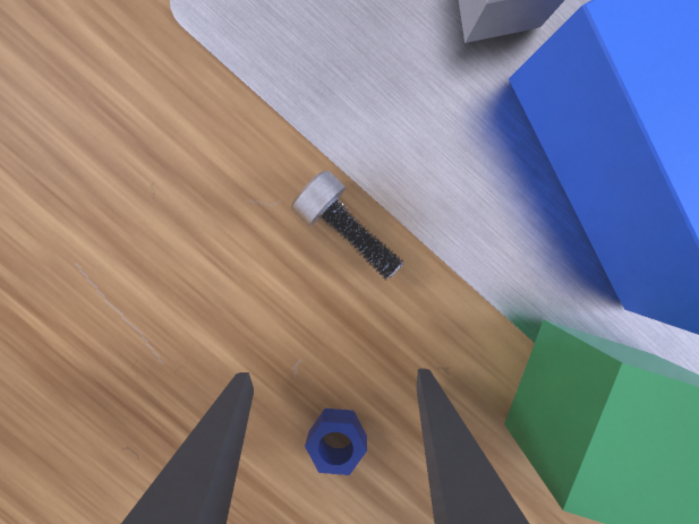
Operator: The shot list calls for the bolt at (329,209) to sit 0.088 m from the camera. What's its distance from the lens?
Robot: 0.103 m
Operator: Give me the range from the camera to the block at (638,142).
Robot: 0.073 m
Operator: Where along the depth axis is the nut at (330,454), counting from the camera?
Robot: 0.117 m
